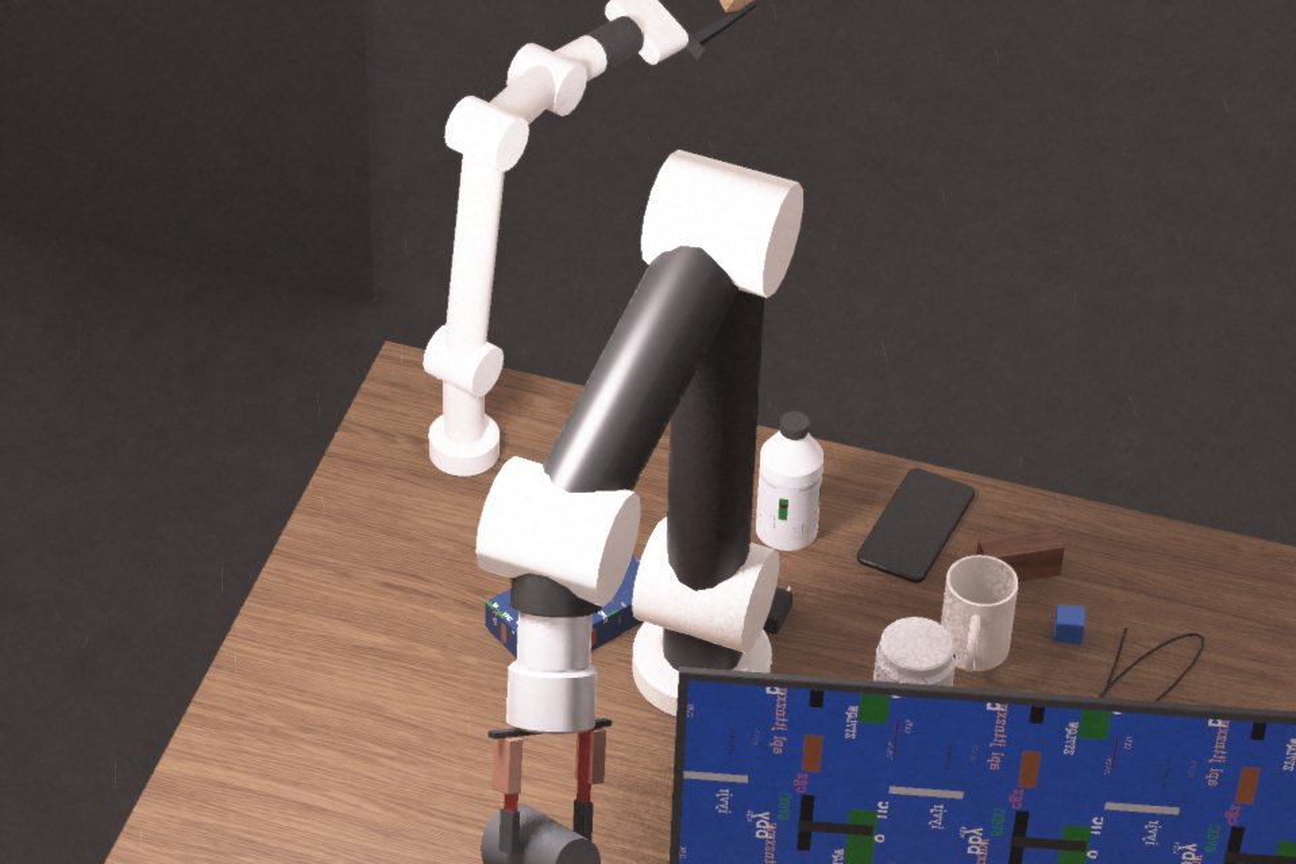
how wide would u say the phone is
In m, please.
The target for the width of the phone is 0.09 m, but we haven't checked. Close to 0.08 m.
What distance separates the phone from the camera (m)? About 3.91 m.
